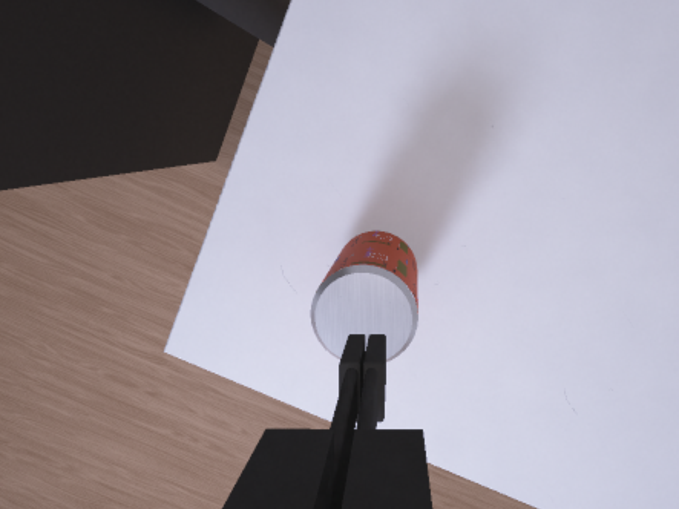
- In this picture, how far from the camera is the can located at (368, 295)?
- That's 285 millimetres.
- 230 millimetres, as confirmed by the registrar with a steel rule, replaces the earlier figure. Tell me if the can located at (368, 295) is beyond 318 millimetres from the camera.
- Nope.
